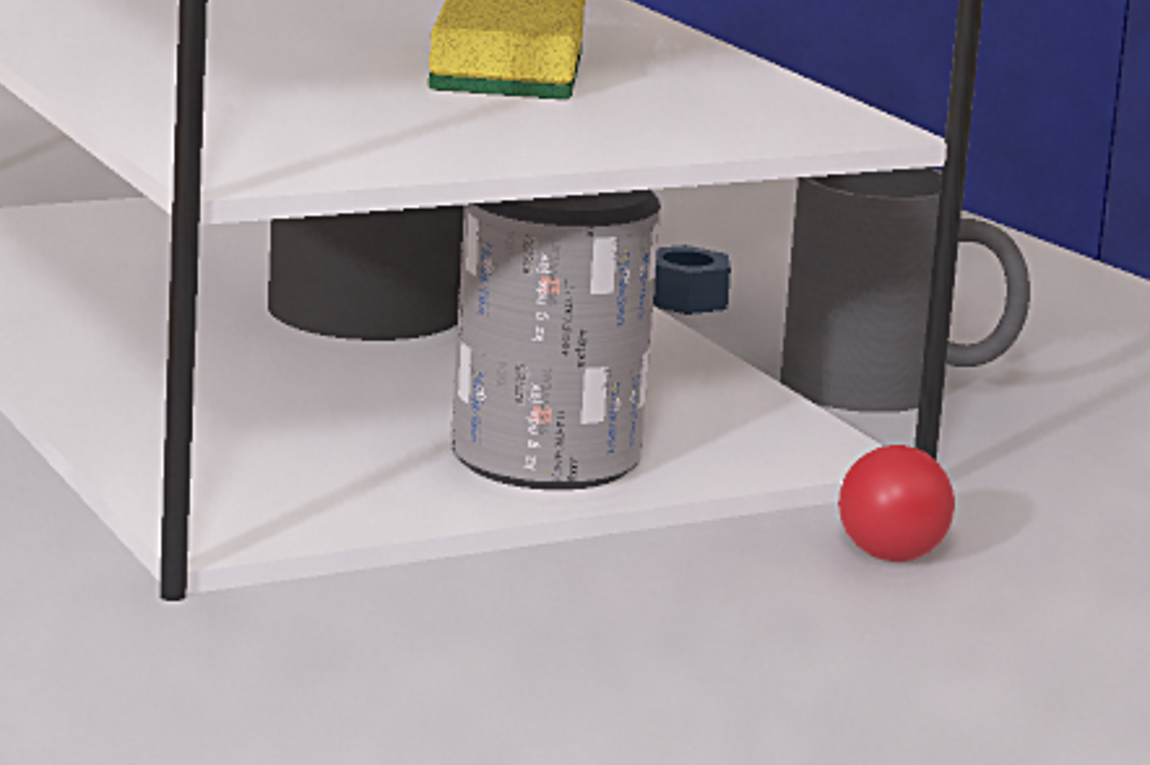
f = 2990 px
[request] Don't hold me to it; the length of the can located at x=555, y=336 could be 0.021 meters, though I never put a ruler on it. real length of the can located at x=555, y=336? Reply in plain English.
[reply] The longest visible dimension of the can located at x=555, y=336 is 0.112 meters.
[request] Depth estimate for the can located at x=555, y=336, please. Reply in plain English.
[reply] The can located at x=555, y=336 is at a depth of 1.108 meters.
